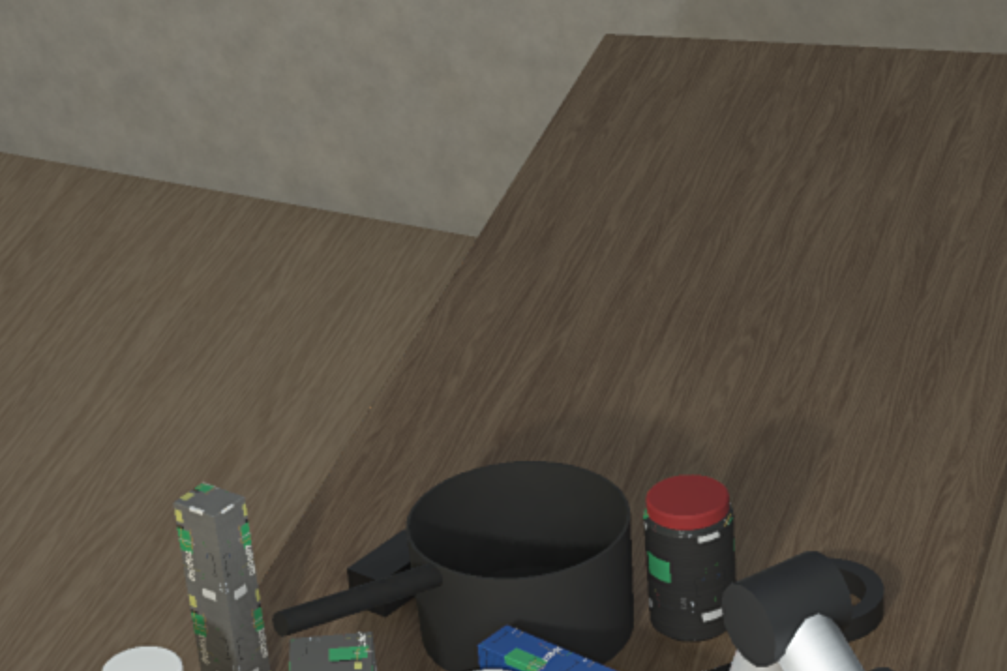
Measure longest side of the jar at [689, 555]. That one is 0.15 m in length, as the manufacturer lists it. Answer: 0.15 m.
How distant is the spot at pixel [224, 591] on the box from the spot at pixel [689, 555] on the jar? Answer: ~0.41 m.
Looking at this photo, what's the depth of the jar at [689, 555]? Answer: ~2.7 m.
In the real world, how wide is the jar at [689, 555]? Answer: ~0.08 m.
